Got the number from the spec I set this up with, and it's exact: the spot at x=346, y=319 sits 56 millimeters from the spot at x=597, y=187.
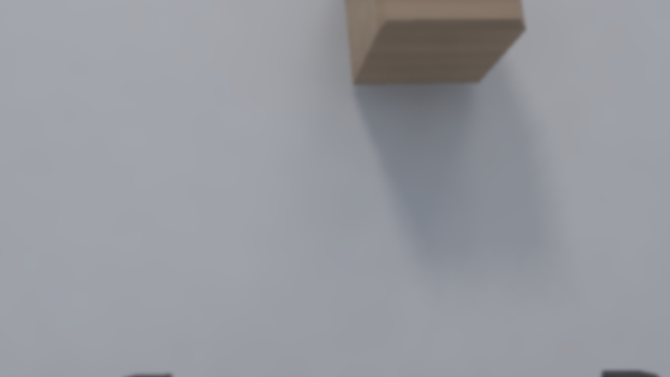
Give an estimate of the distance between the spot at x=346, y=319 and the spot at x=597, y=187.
It's 56 millimeters.
